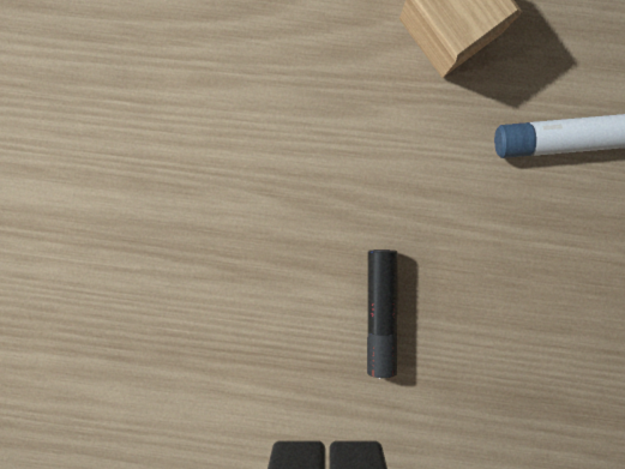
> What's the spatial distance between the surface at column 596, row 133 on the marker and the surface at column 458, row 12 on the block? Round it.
6 centimeters
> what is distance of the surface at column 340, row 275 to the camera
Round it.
22 centimeters
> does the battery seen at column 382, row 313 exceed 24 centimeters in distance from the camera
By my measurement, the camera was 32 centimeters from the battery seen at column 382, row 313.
Yes
